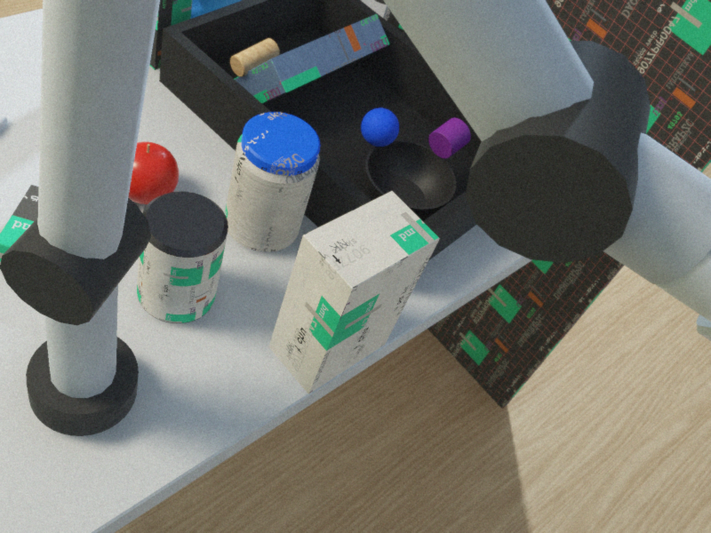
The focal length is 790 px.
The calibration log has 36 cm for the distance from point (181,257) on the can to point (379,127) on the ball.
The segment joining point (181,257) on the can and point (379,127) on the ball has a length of 36 cm.
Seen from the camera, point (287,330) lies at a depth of 83.4 cm.
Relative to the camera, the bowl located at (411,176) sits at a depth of 109.5 cm.
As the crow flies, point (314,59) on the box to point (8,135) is 40.3 cm.
